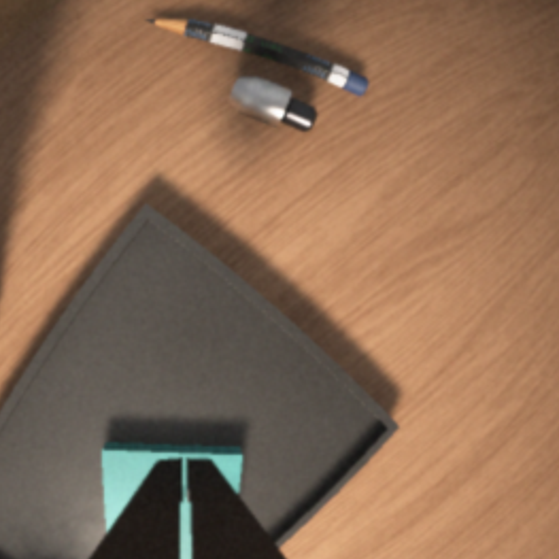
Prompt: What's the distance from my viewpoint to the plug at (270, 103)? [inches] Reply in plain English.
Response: The depth is 6.5 in.

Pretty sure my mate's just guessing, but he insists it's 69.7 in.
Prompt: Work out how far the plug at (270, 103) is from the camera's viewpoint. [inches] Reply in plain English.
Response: Maybe 6.5 in.

